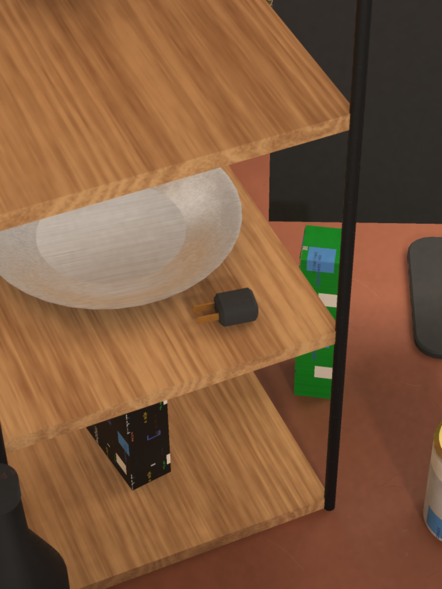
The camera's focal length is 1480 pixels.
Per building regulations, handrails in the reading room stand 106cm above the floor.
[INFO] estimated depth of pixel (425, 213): 142.2cm.
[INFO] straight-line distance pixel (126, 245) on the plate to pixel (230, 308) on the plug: 12.4cm.
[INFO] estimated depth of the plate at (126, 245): 122.9cm.
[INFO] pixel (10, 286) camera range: 120.2cm.
